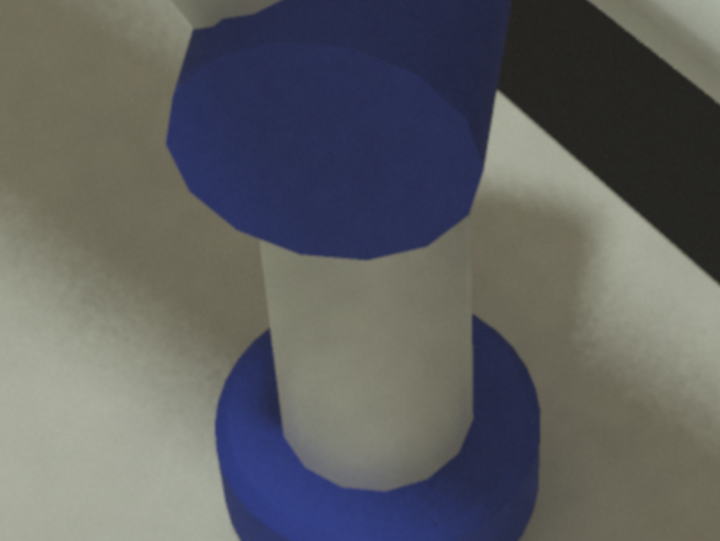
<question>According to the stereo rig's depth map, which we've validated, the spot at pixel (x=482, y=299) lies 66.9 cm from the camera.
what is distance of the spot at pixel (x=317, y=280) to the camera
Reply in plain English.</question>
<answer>The spot at pixel (x=317, y=280) is at a depth of 51.7 cm.</answer>
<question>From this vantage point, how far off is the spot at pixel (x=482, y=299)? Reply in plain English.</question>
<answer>The spot at pixel (x=482, y=299) is at a depth of 66.9 cm.</answer>
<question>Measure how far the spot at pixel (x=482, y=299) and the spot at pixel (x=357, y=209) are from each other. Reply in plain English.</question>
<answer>The Euclidean distance from the spot at pixel (x=482, y=299) to the spot at pixel (x=357, y=209) measures 19.8 cm.</answer>
